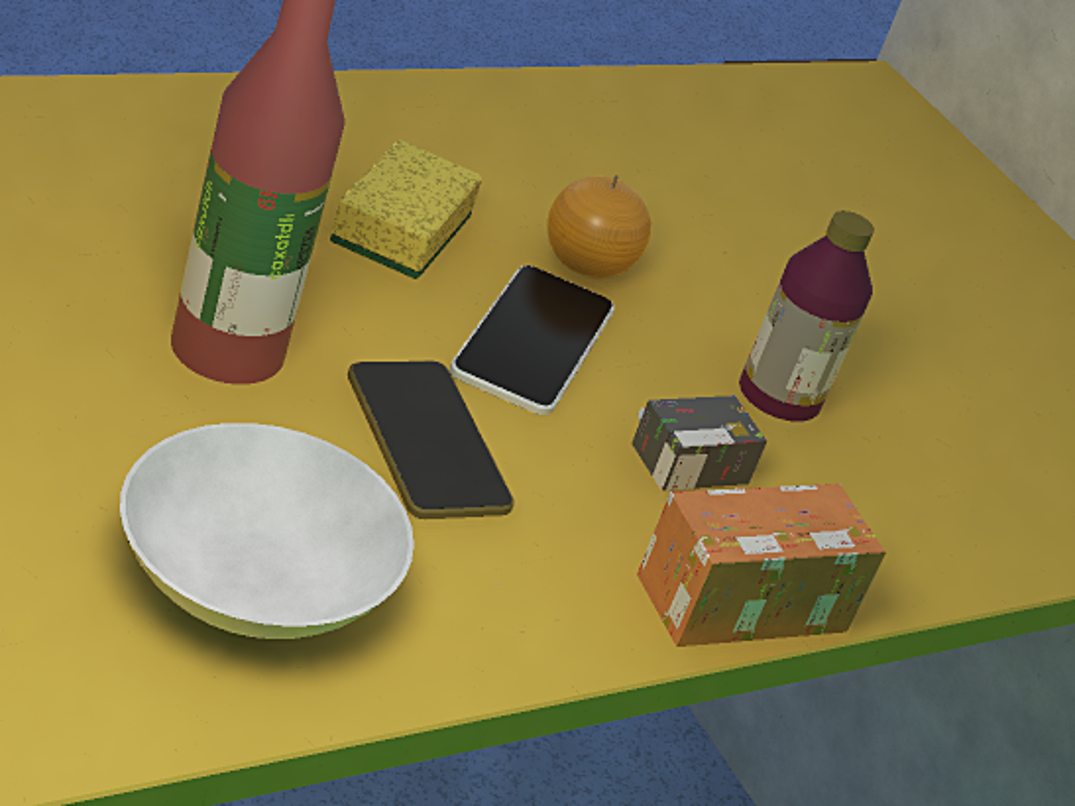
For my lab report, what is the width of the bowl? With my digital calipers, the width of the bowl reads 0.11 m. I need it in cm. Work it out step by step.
True size = 11.0 cm (from the question)
Answer: 11.0 cm
